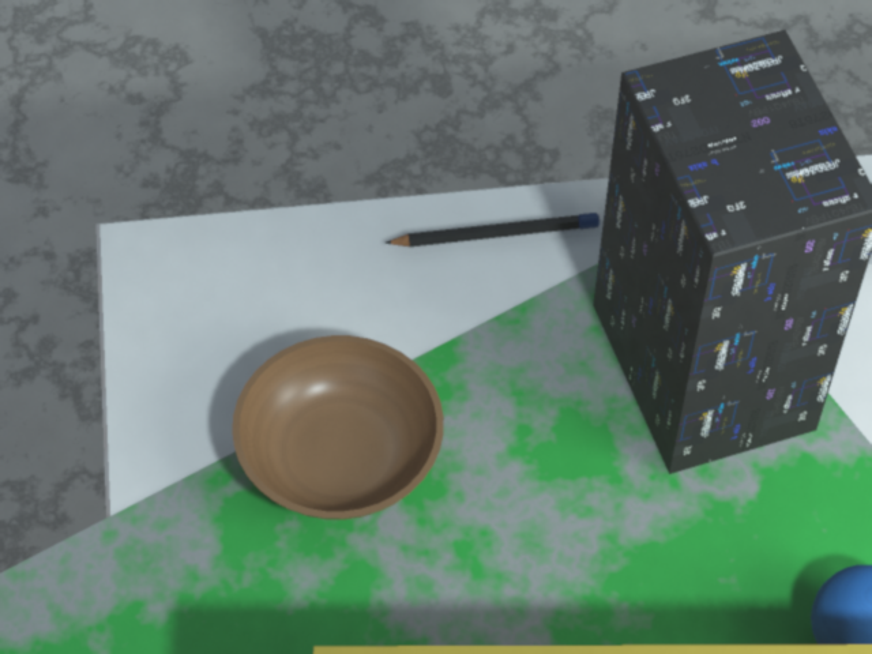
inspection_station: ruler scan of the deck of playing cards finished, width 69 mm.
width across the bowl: 84 mm
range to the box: 758 mm
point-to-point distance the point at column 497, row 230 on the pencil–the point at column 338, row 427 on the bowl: 122 mm
